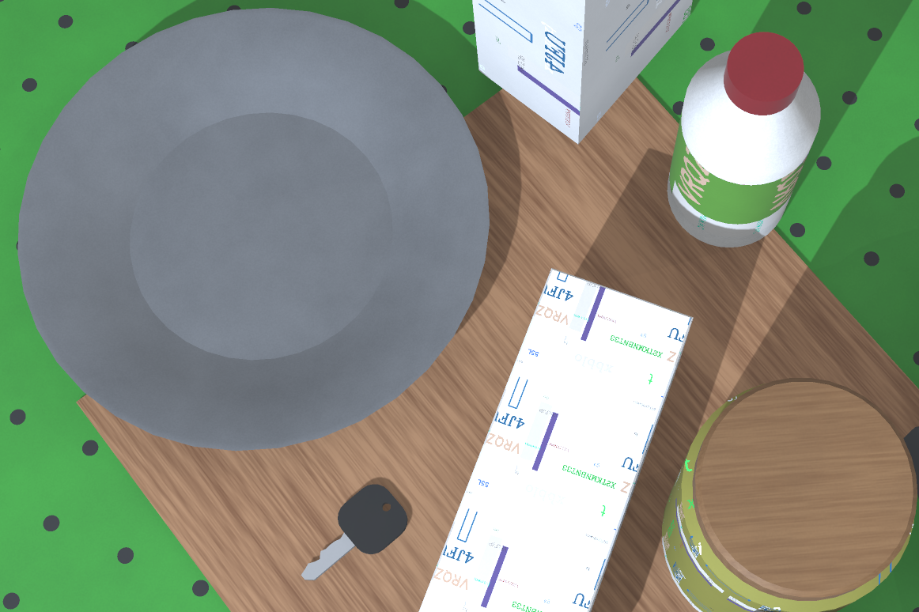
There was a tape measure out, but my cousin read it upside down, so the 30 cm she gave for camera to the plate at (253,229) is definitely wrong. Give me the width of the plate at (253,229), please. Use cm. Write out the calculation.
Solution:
Depth ≈ 69.9 cm
Opposite edges: (22, 284), (483, 173)
Size in the image = √((483 − 22)² + (284 − 173)²) = 474 px
Focal length ≈ 1540 px
Actual size = depth × size in the image ÷ focal length = 69.9 × 474 ÷ 1540 = 21.5 cm
